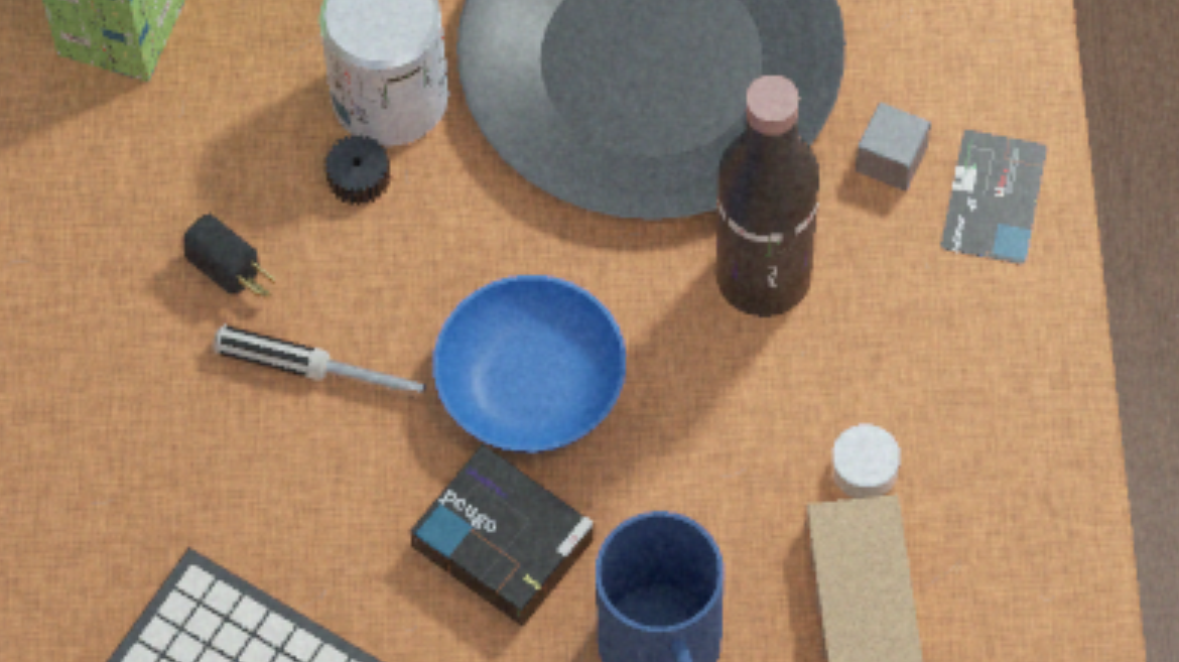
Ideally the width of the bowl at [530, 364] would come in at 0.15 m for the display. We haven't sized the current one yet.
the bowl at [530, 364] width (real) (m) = 0.12
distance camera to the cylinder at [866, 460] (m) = 2.41
